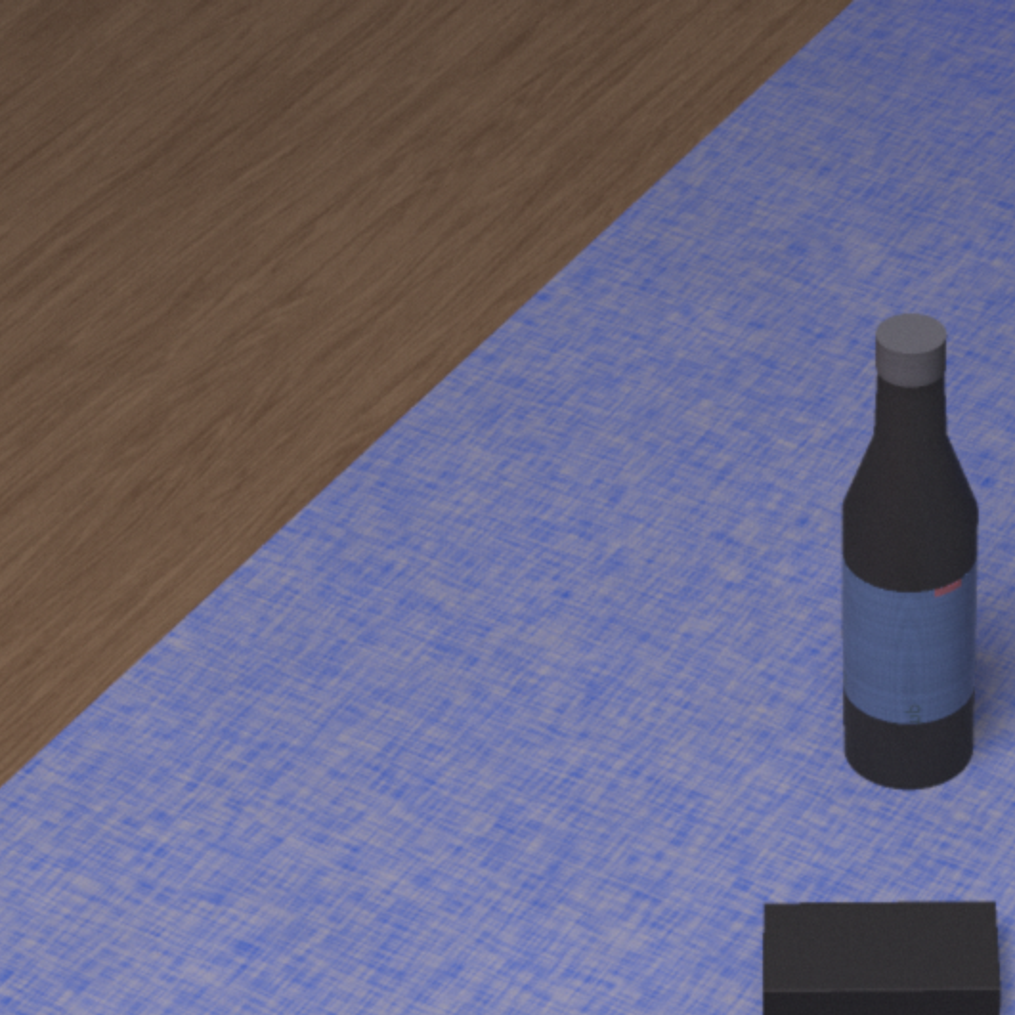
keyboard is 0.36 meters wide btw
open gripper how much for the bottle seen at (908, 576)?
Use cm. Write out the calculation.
Depth ≈ 164.5 cm
Edges: (842, 551), (977, 551)
Apparent size = 977 - 842 = 135 px
Focal length ≈ 3760 px
Actual size = depth × apparent size / focal length = 164.5 × 135 / 3760 = 5.9 cm
